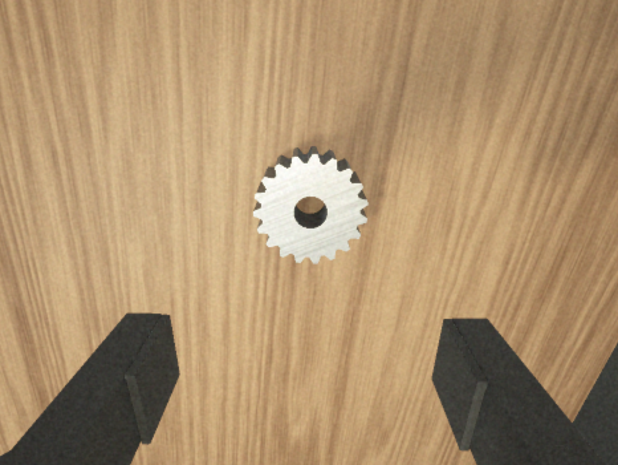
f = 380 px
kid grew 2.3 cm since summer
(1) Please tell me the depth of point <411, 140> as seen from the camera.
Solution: 17.3 cm
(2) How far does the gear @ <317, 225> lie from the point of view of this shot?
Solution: 16.9 cm
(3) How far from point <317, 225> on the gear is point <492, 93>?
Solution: 9.3 cm
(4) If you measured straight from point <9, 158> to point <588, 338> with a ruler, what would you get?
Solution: 31.4 cm
